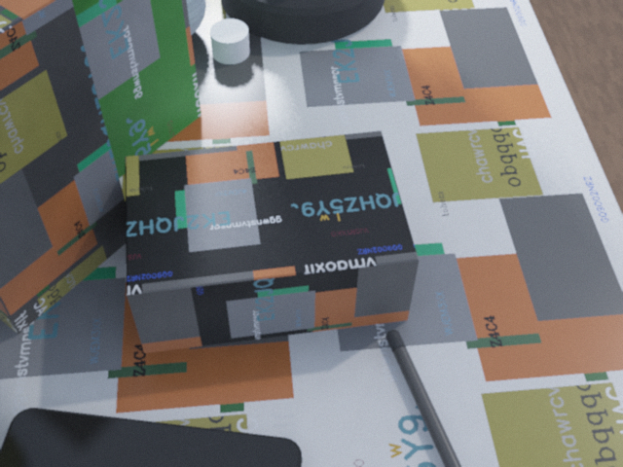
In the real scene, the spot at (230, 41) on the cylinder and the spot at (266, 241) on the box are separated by 24 cm, point to point.
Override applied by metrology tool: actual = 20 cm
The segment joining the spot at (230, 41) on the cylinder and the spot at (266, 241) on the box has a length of 20 cm.
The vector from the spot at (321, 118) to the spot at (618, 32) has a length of 121 cm.
